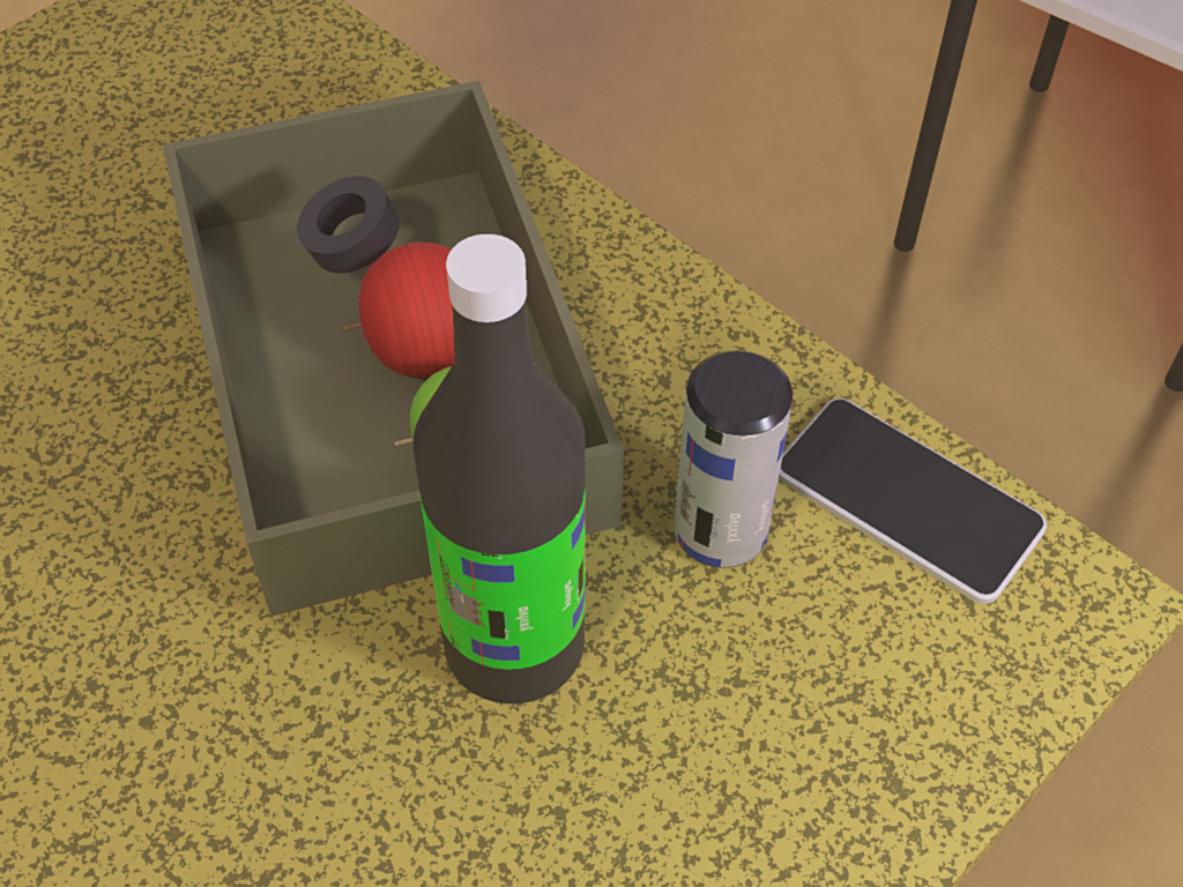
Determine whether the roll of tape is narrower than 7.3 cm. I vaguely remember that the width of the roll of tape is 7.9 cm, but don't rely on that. yes
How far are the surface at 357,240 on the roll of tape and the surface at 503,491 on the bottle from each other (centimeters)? 29.1 cm
